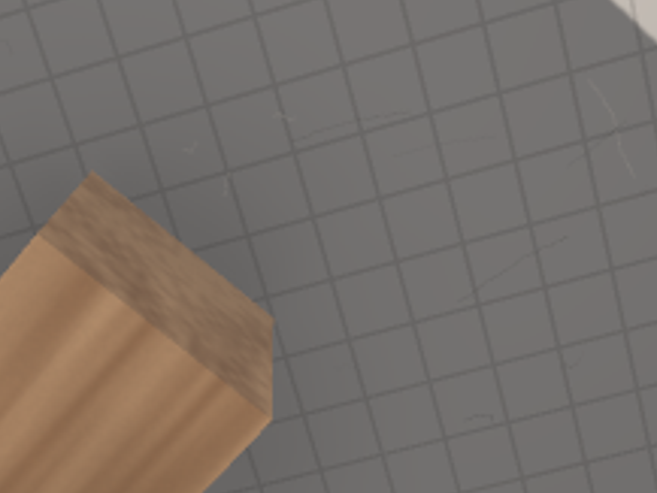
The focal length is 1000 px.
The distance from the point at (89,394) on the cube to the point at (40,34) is 5.6cm.
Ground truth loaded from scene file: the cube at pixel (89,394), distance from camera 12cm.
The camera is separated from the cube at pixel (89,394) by 12cm.
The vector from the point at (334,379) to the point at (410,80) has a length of 4.9cm.
